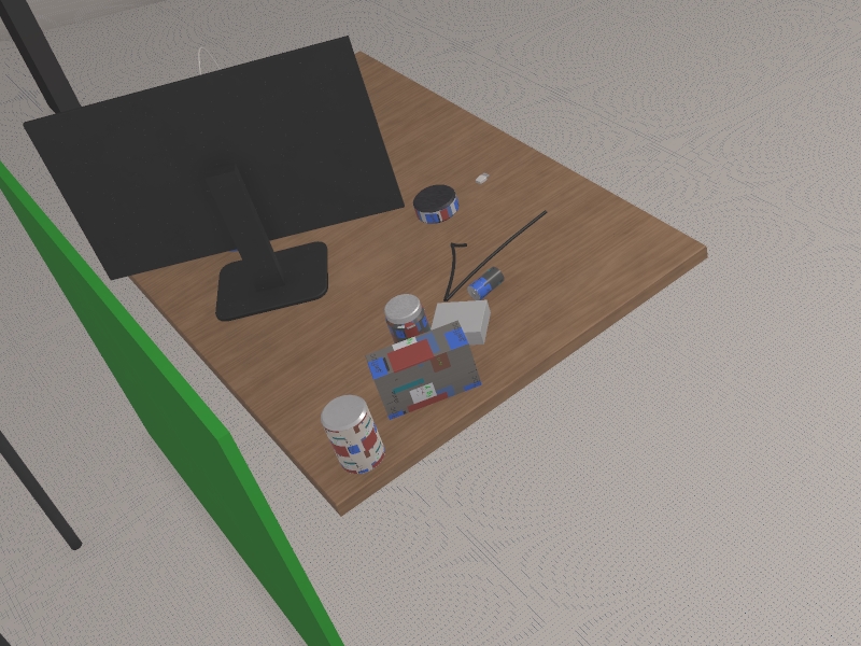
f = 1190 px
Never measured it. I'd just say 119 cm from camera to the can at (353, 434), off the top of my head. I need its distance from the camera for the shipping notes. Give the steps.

Actual size: about 7.0 cm
Edge pixels: (331, 443), (374, 425)
Size in pixels = sqrt((374 - 331)^2 + (443 - 425)^2) = 47 px
Distance = focal length * actual size / size in pixels = 1190 * 7.0 / 47 = 177.2 cm
